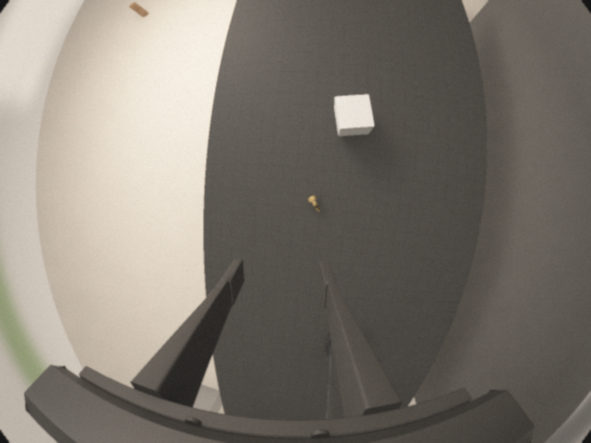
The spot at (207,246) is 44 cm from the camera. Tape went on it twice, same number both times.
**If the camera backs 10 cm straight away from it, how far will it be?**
54 cm.

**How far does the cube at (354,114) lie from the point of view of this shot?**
30.9 cm.

